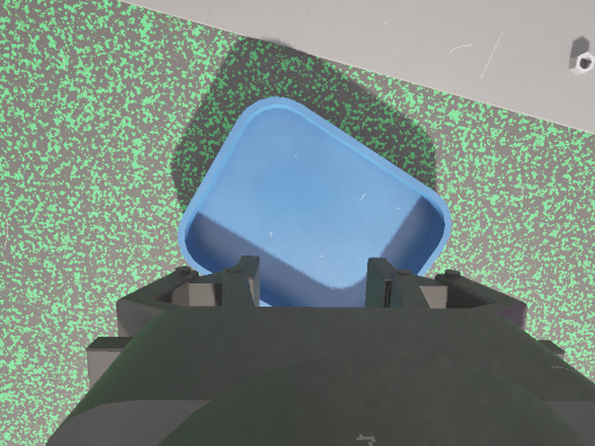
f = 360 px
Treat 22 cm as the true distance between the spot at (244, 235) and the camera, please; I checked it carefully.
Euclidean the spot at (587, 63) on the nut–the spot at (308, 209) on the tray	18 cm.
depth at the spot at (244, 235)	22 cm.
